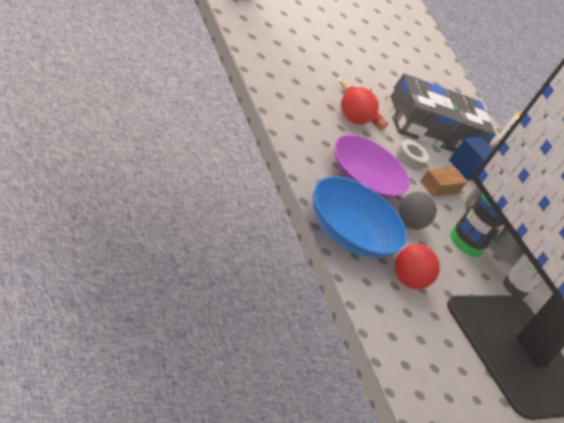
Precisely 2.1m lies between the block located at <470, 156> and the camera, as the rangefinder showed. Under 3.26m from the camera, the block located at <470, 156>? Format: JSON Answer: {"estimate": true}
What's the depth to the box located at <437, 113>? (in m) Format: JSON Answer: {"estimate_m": 2.1}
